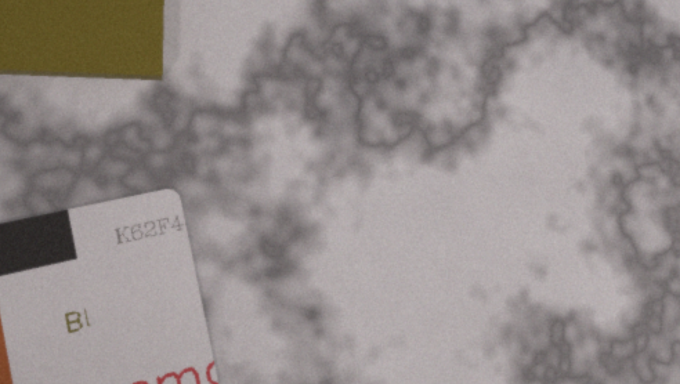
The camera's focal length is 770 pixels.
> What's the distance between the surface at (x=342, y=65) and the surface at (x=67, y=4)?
Approx. 7.3cm.
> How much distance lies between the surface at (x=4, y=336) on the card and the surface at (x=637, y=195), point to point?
Approx. 17.8cm.
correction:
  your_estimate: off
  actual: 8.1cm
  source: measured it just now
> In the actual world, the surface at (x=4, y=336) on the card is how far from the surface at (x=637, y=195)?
8.1cm.
